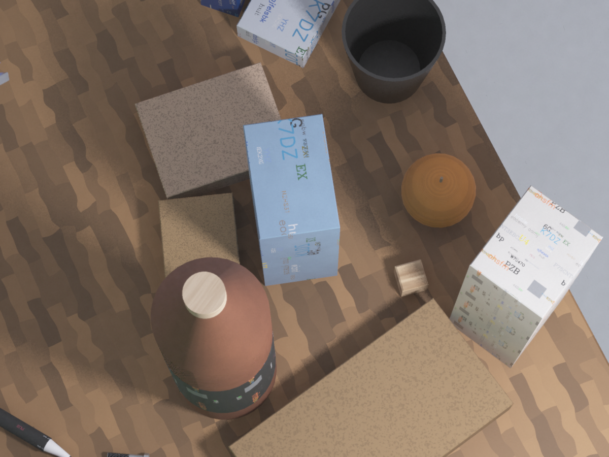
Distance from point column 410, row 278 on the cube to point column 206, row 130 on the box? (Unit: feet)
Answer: 0.7 feet.
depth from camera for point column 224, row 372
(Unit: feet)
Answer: 4.2 feet.
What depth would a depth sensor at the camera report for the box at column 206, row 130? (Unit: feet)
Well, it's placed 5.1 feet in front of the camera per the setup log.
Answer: 5.1 feet.
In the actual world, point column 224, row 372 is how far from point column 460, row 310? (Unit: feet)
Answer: 0.9 feet.
